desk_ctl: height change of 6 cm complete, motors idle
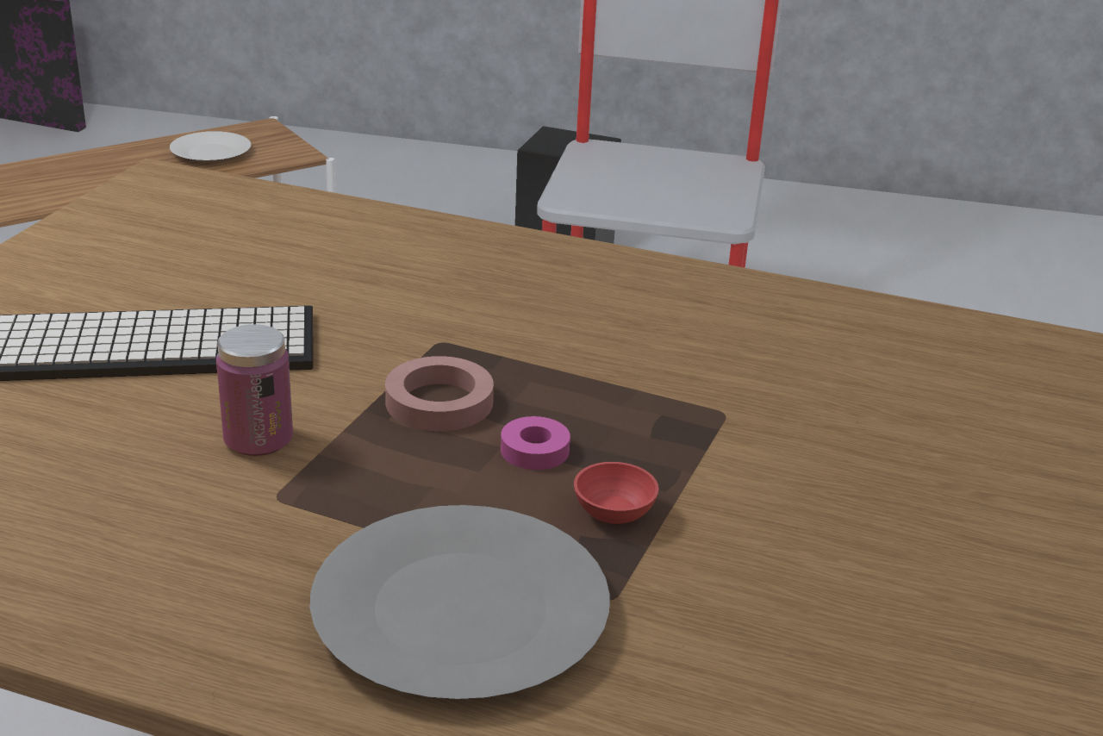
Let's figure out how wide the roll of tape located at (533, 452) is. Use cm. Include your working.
Distance ≈ 137.3 cm
Edge pixels: (501, 442), (569, 442)
Size in the image = 569 - 501 = 68 px
Focal length ≈ 1380 px
Real size = distance * size in the image / focal length = 137.3 * 68 / 1380 = 6.8 cm
